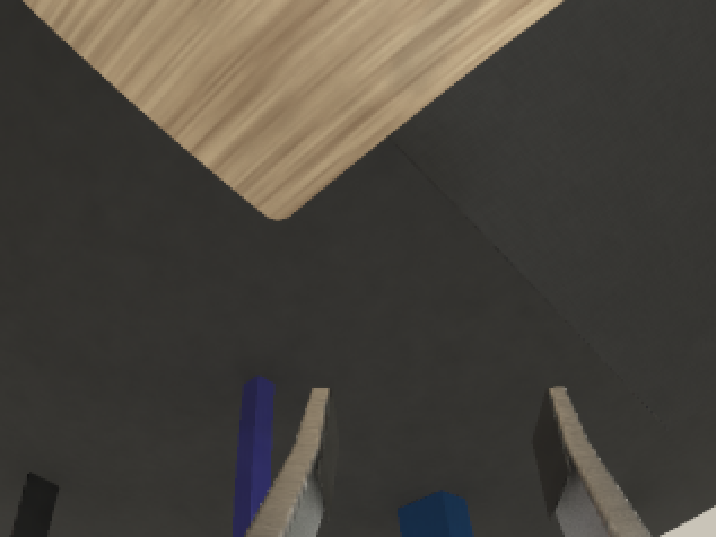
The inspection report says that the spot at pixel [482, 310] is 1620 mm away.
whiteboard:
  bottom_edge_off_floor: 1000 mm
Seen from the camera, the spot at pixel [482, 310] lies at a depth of 1620 mm.
